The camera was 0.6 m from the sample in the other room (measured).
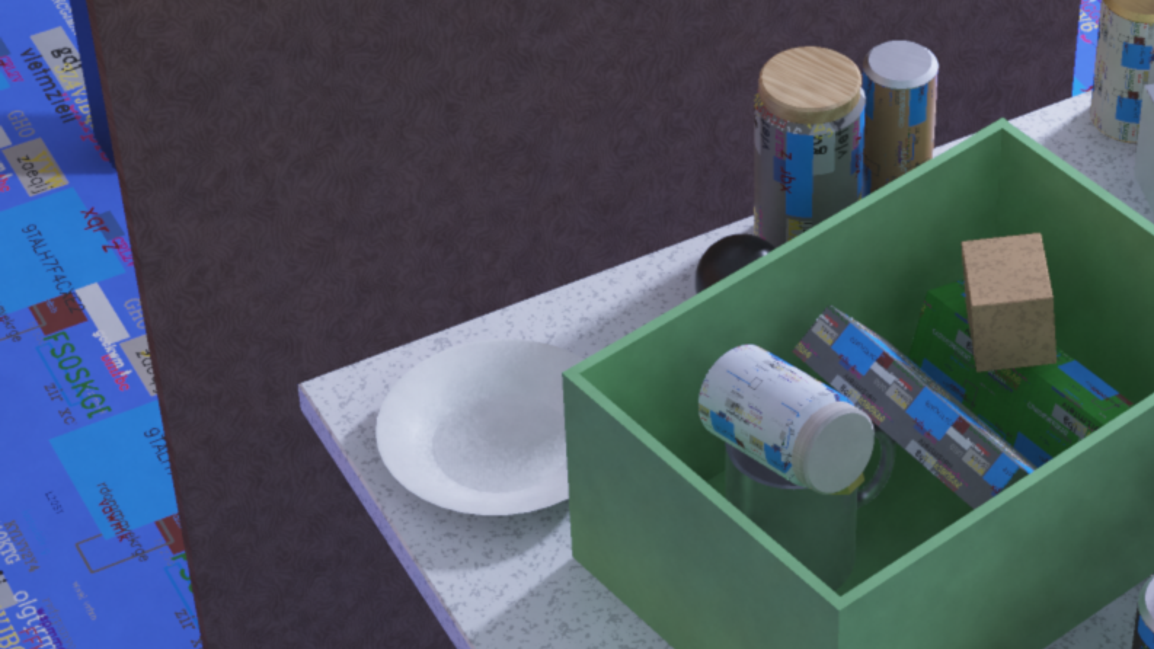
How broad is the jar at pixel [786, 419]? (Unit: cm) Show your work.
Distance from the camera ≈ 199.7 cm
Edges: (761, 462), (811, 378)
Apparent size = √((811 - 761)² + (462 - 378)²) = 98 px
Focal length ≈ 3250 px
Physical size = distance from the camera · apparent size / focal length = 199.7 · 98 / 3250 = 6.0 cm
